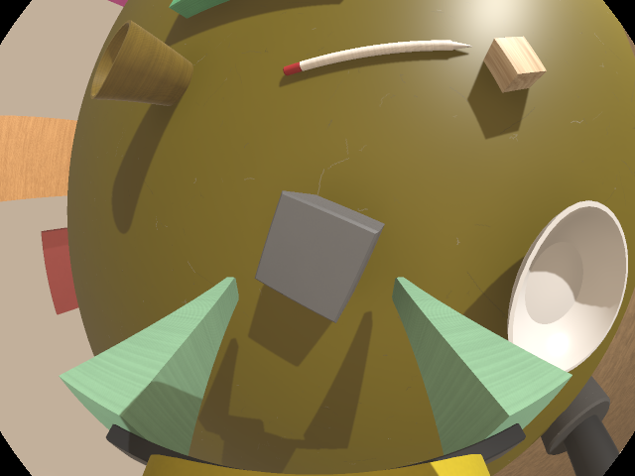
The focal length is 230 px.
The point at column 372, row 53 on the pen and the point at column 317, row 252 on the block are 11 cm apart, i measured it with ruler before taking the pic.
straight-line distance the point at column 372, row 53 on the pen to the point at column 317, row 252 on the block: 11 cm
